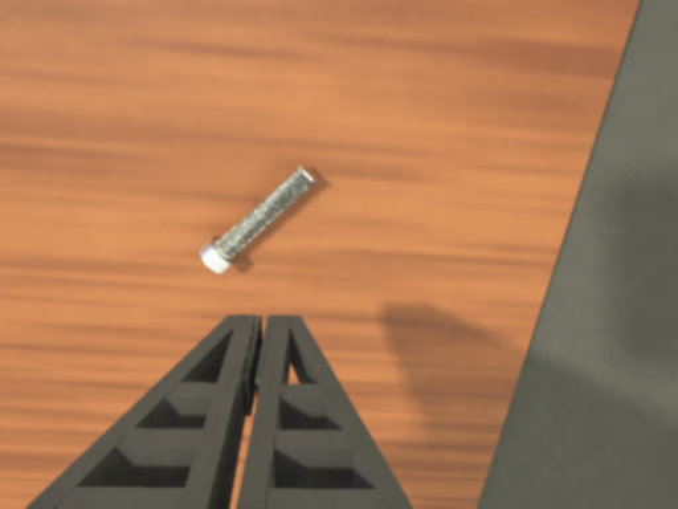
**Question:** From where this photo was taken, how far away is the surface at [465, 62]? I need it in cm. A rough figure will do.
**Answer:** roughly 10 cm

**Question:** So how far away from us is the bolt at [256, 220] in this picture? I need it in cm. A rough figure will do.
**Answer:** roughly 11 cm

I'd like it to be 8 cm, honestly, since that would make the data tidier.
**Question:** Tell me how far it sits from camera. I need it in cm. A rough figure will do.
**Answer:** roughly 11 cm

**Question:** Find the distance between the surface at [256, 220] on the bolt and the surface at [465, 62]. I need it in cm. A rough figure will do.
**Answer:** roughly 5 cm

